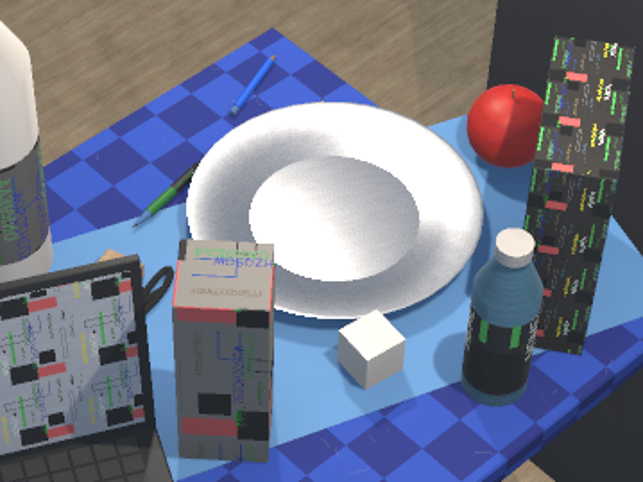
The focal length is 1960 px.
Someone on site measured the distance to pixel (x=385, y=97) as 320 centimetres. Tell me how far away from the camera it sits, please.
320 centimetres
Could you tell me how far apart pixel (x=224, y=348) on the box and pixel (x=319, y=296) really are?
23 centimetres
